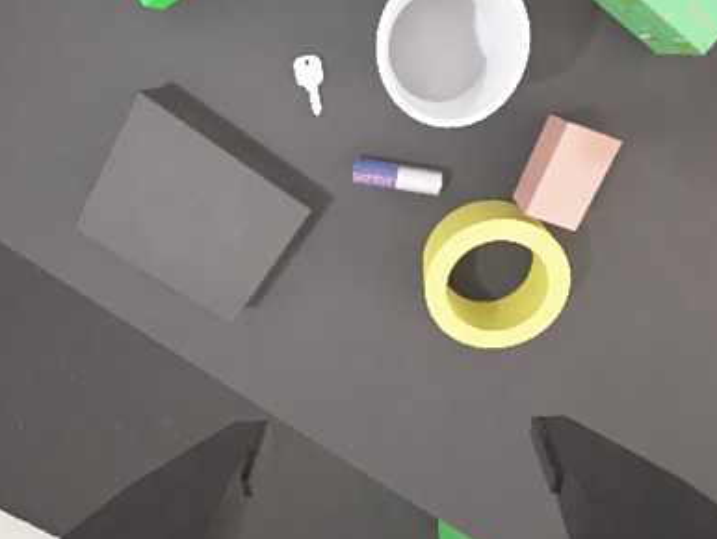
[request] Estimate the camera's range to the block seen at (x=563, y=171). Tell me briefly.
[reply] Measured from the camera, the block seen at (x=563, y=171) is 320 millimetres away.
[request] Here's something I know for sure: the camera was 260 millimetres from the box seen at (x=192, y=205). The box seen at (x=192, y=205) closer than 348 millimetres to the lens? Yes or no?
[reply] Yes.
